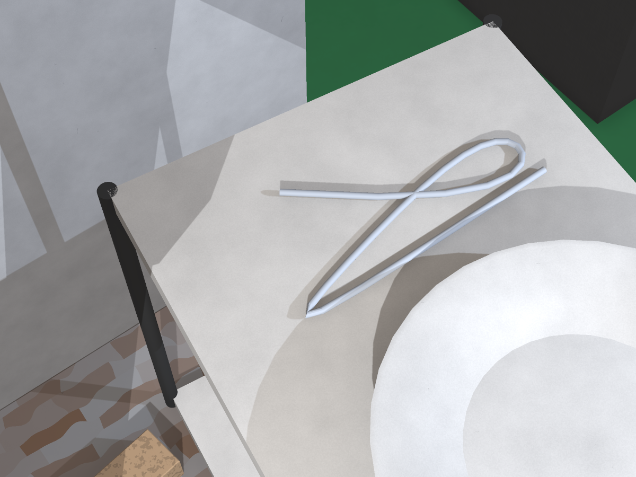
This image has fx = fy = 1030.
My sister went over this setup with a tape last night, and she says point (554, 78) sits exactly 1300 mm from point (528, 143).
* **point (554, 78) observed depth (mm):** 1728
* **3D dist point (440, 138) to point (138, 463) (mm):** 288
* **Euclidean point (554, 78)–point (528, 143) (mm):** 1300
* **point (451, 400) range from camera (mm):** 409
